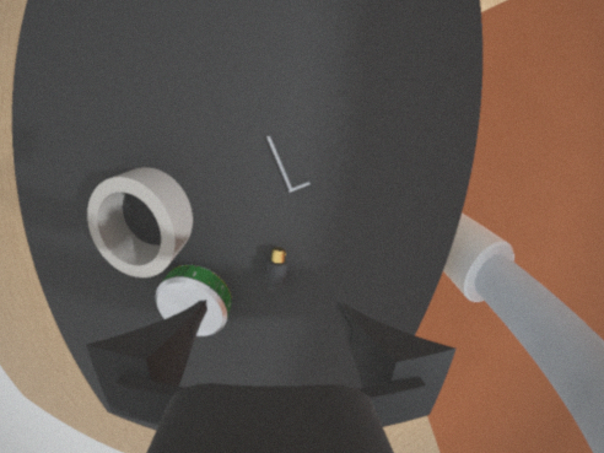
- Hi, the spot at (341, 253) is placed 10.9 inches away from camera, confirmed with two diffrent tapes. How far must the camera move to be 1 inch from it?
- 9.9 inches
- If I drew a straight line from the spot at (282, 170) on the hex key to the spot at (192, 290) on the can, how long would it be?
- 5.9 inches
